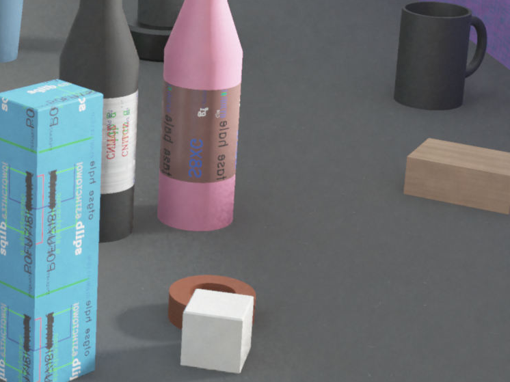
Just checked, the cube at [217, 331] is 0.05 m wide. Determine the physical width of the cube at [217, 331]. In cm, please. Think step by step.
True size = 5.0 cm, as given
Answer: 5.0 cm
